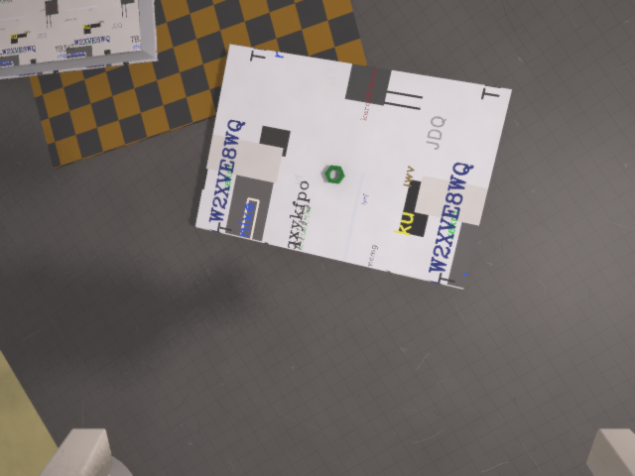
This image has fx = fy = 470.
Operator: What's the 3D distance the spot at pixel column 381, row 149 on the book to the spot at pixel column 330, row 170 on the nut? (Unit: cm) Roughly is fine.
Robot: 4
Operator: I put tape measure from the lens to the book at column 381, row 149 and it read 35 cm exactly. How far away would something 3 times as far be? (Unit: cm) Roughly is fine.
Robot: 105
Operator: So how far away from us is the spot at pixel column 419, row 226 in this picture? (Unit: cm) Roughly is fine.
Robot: 35
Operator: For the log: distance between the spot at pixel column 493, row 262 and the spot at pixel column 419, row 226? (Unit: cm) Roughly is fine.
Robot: 7
